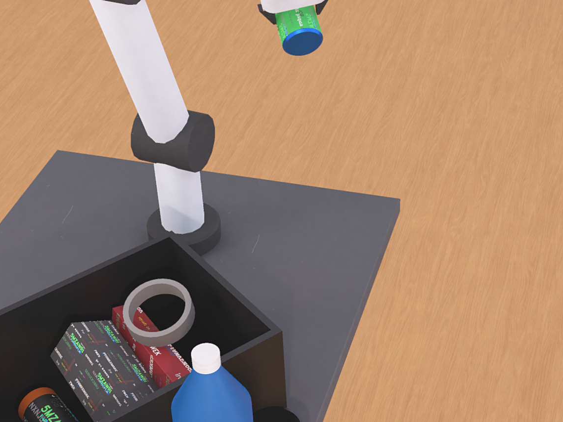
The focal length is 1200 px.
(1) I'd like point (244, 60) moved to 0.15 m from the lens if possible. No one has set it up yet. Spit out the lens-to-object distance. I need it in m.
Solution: Around 4.11 m.
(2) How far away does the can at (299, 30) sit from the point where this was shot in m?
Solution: Around 2.1 m.
